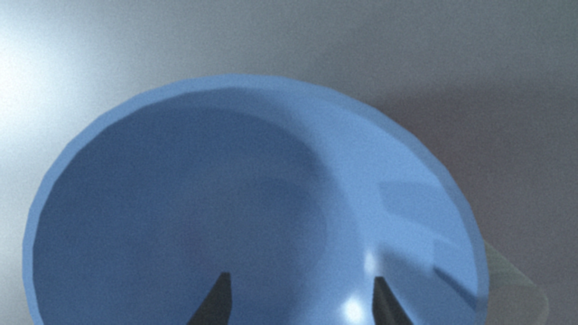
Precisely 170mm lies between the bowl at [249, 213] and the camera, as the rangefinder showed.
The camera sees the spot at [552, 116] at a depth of 154mm.
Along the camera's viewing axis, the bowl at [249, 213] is 170mm out.
